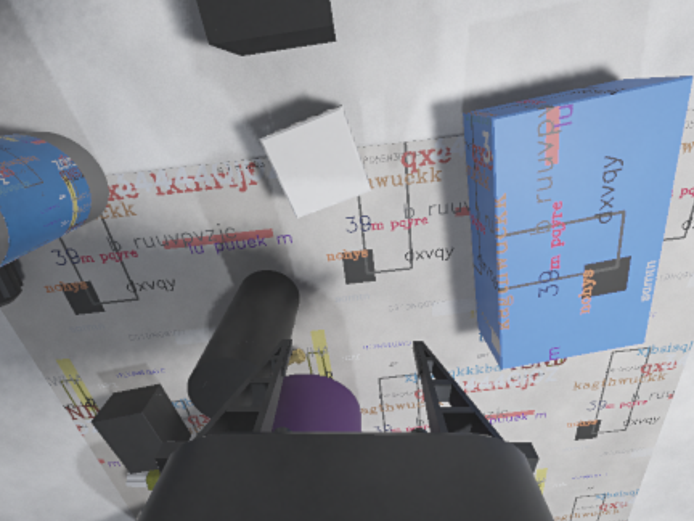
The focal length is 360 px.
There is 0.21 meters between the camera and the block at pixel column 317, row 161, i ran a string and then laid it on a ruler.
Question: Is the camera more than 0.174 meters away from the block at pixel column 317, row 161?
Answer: yes

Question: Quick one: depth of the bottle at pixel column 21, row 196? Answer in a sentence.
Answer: Relative to the camera, the bottle at pixel column 21, row 196 sits at a depth of 0.198 meters.

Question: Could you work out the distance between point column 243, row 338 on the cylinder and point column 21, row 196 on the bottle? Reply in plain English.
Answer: Straight-line distance, point column 243, row 338 on the cylinder to point column 21, row 196 on the bottle: 0.132 meters.

